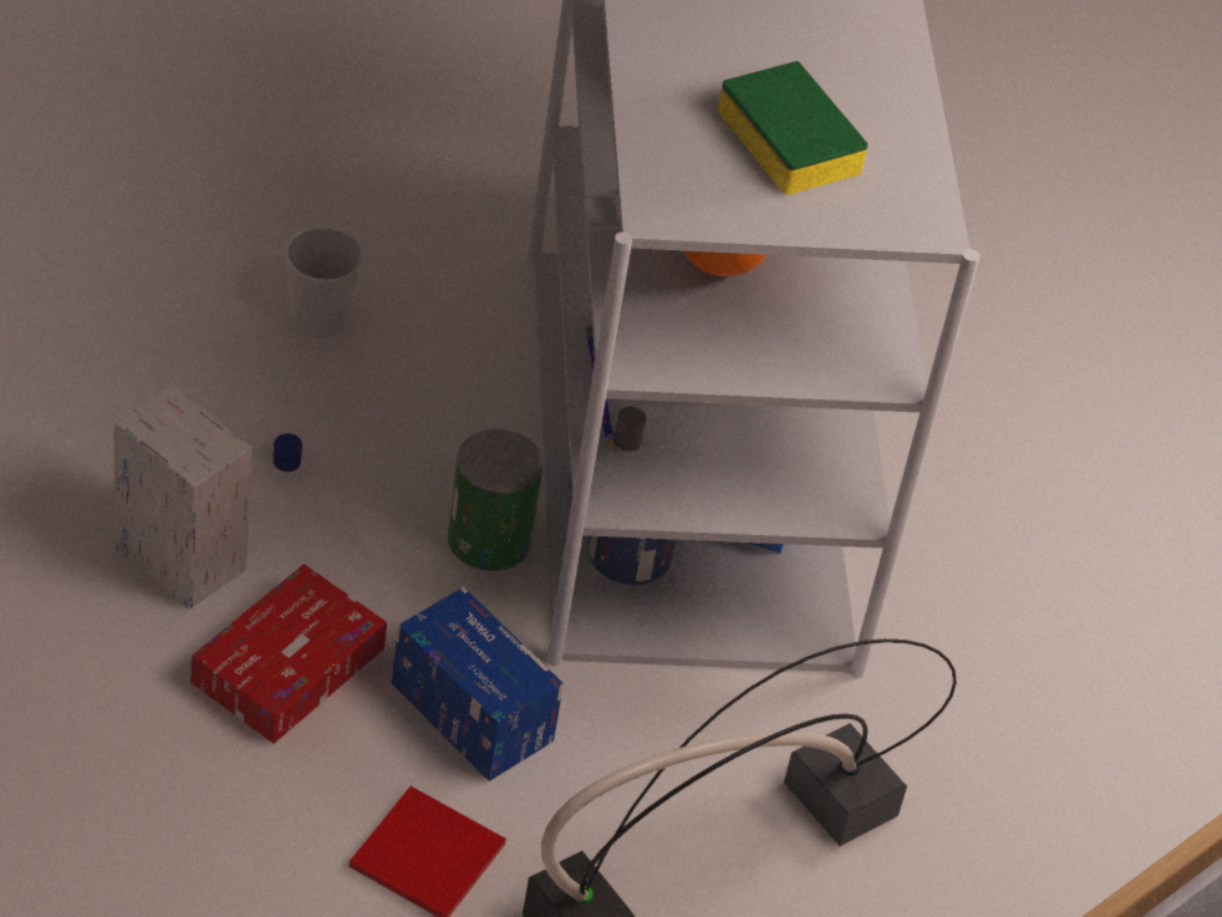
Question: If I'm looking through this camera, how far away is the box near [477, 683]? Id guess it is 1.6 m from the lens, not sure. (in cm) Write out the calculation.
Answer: Real span ≈ 10.3 cm
Endpoints: (433, 725), (518, 640)
Span in the image = √((518 − 433)² + (725 − 640)²) = 120 px
Focal length ≈ 3180 px
Depth = focal length × real span / span in the image = 3180 × 10.3 / 120 = 273.0 cm
